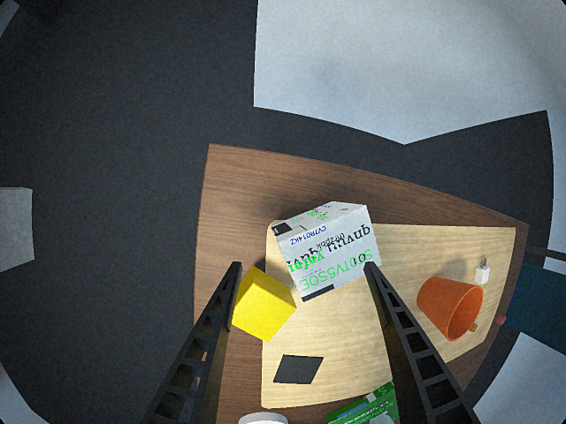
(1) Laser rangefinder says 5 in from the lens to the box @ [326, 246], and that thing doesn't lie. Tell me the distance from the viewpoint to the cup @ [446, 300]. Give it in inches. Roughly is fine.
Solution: about 7 in
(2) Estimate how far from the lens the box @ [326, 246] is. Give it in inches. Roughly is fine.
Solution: 5 in
